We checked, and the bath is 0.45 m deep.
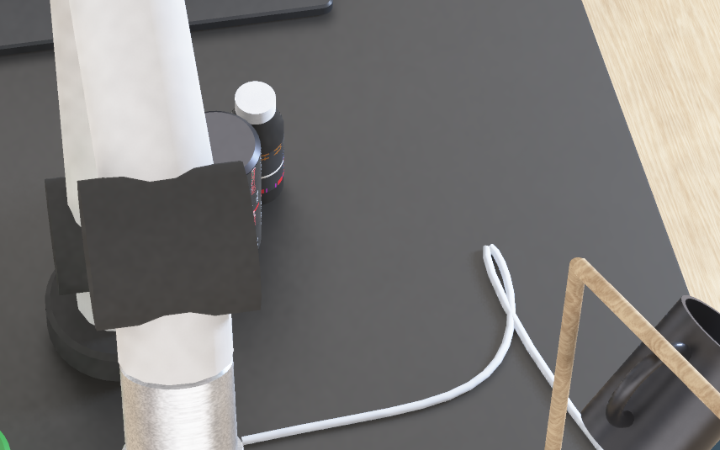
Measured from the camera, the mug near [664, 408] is 1.91 m away.
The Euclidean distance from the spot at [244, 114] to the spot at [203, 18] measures 0.19 m.
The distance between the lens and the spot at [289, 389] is 2.4 m.
